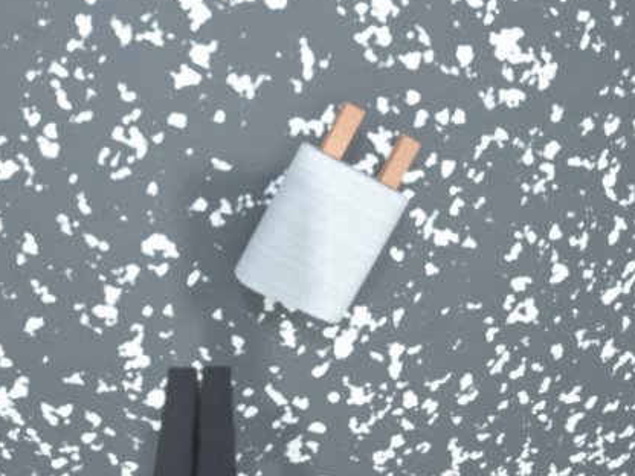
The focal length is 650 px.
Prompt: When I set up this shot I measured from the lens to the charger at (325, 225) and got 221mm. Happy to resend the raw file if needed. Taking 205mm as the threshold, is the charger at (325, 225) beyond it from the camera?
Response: Yep.

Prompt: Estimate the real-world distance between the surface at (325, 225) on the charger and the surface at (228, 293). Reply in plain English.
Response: Straight line: 49mm.

